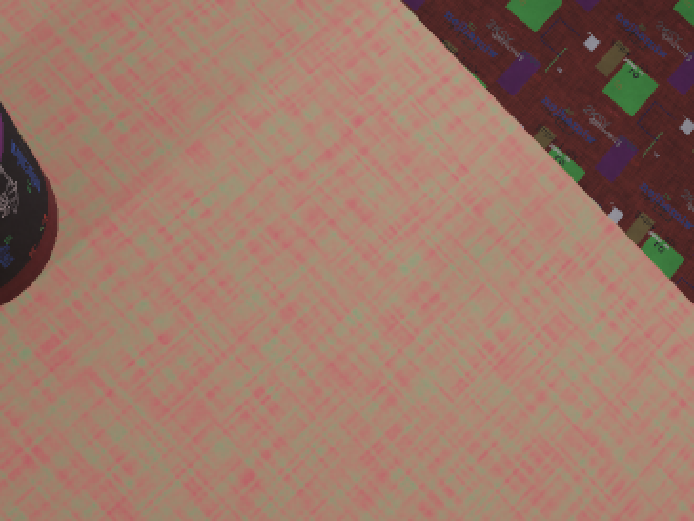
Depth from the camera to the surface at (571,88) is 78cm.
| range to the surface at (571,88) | 78cm |
